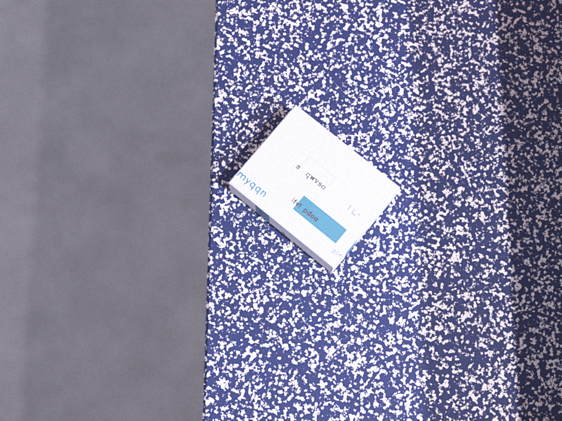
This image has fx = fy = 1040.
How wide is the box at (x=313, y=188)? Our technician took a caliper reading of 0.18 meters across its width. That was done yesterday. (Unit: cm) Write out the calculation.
Actual size: about 18.0 cm, as given
So the width is 18.0 cm.
